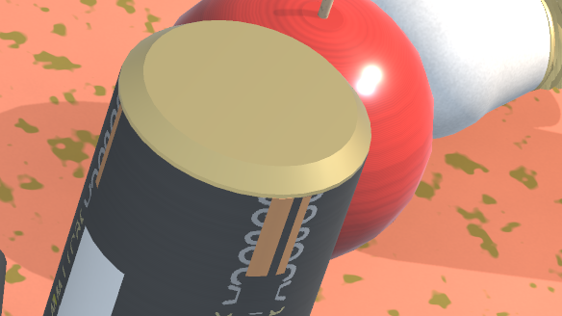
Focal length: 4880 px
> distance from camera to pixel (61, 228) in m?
1.15 m
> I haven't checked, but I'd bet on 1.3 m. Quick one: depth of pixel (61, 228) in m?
1.15 m
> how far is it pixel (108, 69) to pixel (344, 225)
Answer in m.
0.097 m
